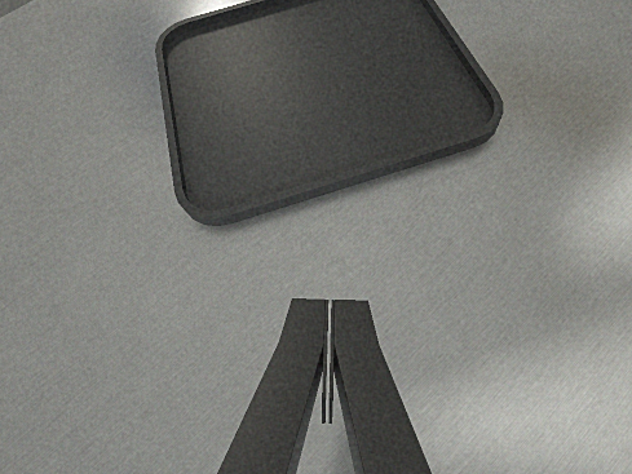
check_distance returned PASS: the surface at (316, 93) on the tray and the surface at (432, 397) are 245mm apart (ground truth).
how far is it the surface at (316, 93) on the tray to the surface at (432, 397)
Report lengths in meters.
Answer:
It's 0.245 m, as stated.
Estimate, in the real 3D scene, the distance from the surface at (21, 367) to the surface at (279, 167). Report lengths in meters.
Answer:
Straight line: 0.216 m.
